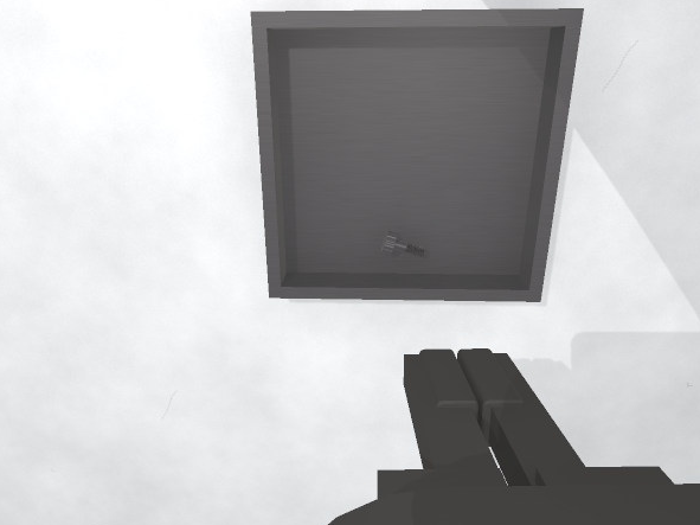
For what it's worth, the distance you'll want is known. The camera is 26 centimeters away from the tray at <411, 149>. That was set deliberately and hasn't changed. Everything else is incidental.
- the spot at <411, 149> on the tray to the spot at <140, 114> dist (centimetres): 13.7
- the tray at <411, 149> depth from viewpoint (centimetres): 26
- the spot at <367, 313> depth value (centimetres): 29.9
